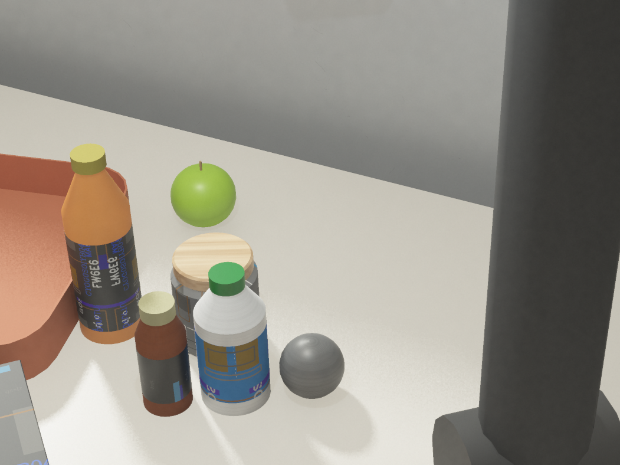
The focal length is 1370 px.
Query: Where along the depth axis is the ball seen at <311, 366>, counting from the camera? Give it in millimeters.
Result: ~1156 millimetres
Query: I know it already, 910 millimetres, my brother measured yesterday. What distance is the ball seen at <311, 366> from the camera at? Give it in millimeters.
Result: 910 millimetres
